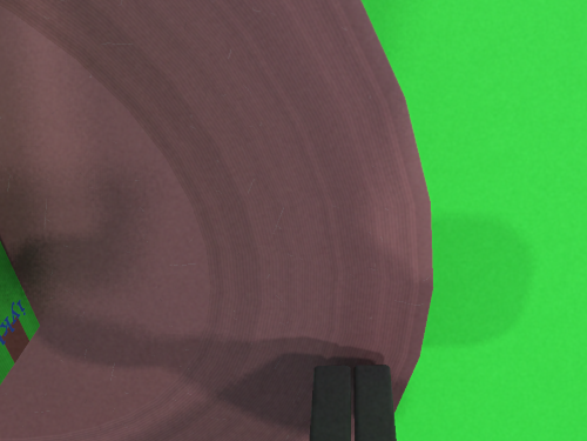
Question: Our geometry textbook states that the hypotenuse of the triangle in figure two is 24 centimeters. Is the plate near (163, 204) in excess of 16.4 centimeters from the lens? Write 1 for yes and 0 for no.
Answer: 0

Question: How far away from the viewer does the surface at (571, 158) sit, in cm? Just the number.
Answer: 11.2

